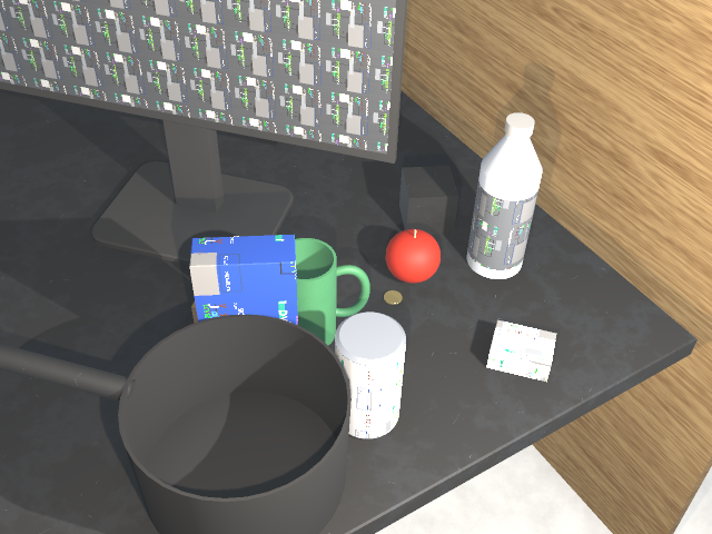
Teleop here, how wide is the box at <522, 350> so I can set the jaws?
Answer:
That'd be about 6.3 centimeters.
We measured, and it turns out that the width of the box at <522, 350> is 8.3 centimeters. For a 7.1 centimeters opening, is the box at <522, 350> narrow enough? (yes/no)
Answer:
No
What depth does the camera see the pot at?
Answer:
The camera is 110.8 centimeters from the pot.
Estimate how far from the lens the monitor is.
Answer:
It's 121.5 centimeters away.
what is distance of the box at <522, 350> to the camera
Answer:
116.8 centimeters.
